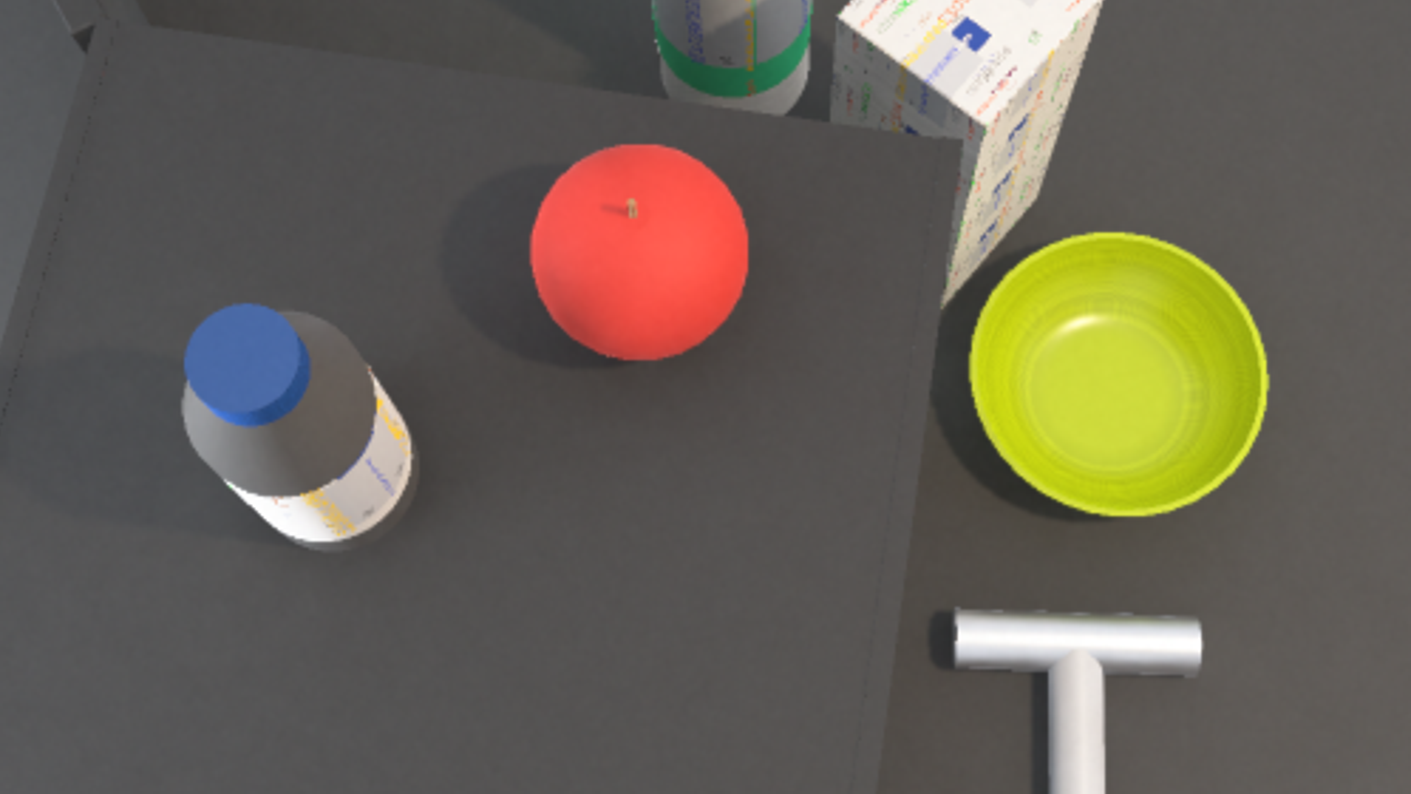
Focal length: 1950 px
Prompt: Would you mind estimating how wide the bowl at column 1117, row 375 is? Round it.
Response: 14 cm

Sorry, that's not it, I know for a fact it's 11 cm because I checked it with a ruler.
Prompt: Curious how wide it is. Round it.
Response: 11 cm

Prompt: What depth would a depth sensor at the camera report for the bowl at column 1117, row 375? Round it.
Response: 76 cm

